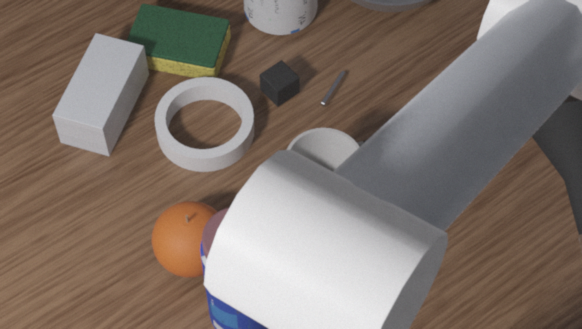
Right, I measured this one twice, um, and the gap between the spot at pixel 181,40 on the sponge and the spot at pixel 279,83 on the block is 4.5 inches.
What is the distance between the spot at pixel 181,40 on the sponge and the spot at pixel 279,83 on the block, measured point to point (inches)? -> 4.5 inches
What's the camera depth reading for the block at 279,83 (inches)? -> 46.5 inches
